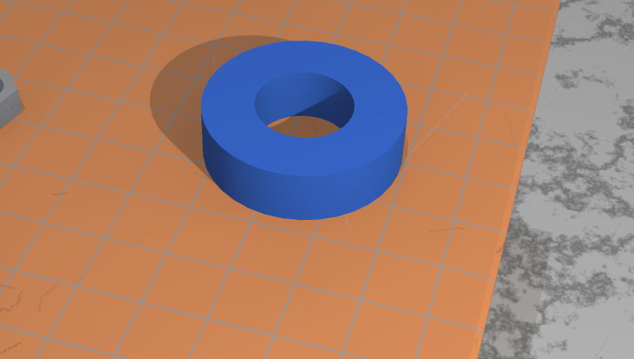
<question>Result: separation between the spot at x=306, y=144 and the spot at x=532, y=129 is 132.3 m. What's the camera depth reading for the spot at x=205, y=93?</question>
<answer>About 37.3 cm.</answer>
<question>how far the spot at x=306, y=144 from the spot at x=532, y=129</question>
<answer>132.3 m can't be right. It looks like about 132.3 cm.</answer>
